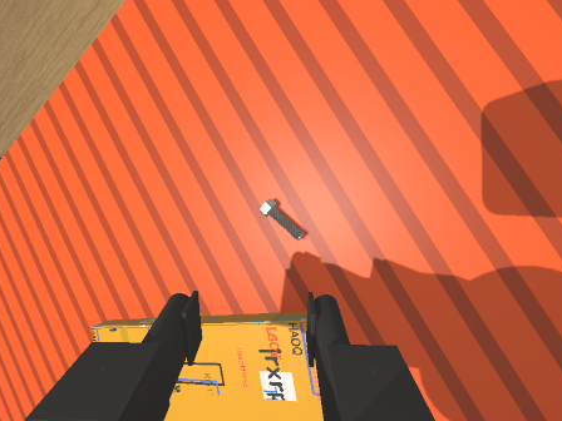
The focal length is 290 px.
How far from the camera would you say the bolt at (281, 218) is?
16.8 cm
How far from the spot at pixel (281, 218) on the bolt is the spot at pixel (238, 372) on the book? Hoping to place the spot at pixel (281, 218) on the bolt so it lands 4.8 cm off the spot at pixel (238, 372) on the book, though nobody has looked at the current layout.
9.7 cm
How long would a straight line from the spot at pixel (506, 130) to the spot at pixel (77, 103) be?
28.3 cm
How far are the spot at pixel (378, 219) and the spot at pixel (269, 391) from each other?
11.7 cm
